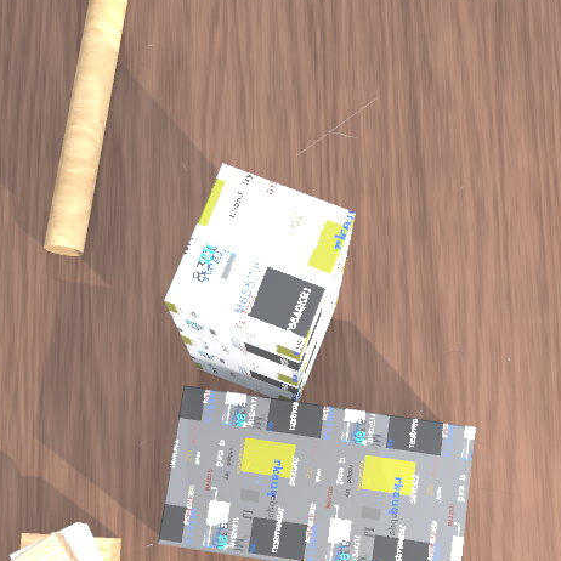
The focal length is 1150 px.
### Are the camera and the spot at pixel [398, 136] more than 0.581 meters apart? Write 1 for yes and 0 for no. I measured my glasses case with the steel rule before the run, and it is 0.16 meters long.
1.

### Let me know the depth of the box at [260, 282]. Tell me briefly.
0.522 meters, roughly.

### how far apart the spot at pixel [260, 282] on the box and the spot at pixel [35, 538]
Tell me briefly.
About 0.233 meters apart.

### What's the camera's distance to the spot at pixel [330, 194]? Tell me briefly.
Approximately 0.739 meters.

